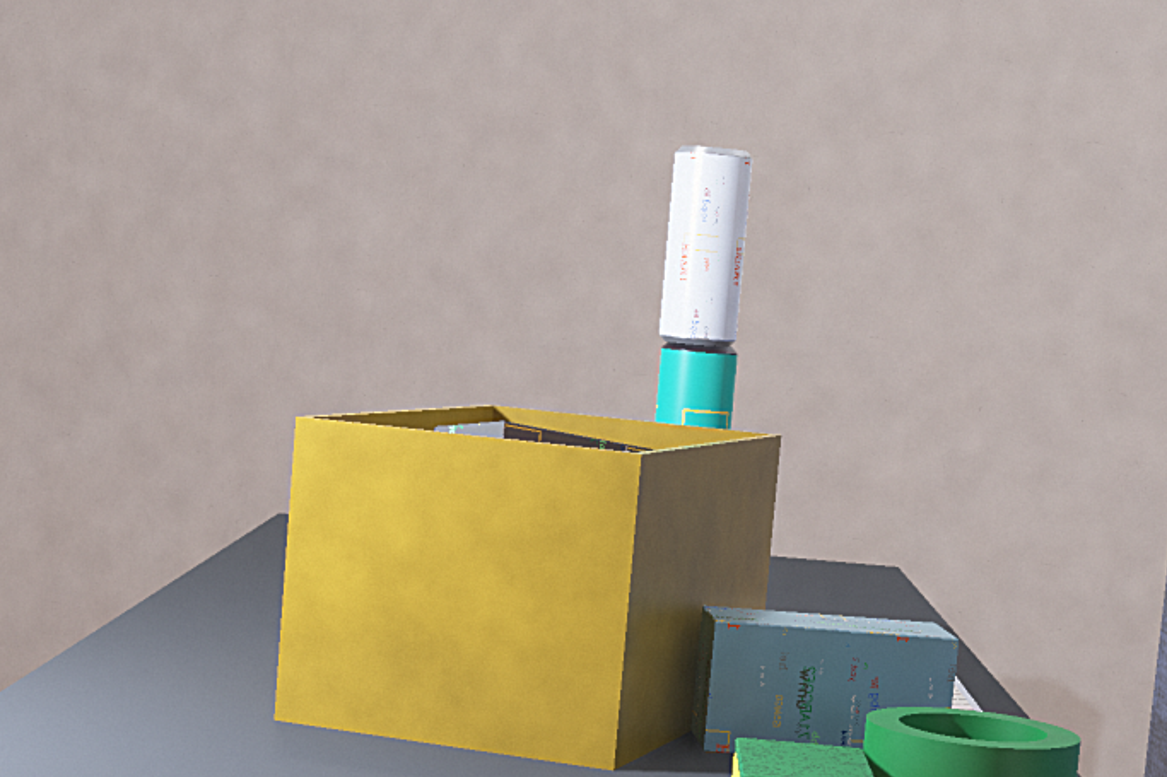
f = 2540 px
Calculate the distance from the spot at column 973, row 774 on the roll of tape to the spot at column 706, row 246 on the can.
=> 0.58 m
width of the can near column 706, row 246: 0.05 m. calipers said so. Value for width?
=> 0.05 m
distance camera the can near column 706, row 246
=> 1.68 m
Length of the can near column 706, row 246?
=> 0.13 m
